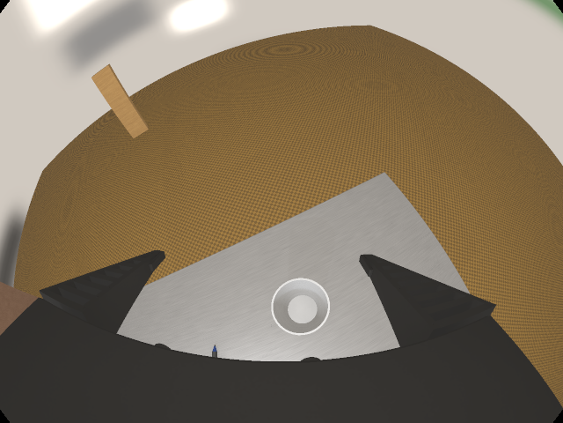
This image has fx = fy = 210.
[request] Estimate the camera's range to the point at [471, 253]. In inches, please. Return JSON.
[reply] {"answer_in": 40.2}
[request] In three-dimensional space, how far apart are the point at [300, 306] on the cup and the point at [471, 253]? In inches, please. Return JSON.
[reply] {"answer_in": 55.3}
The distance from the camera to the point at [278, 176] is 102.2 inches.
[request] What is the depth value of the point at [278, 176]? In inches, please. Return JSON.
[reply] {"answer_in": 102.2}
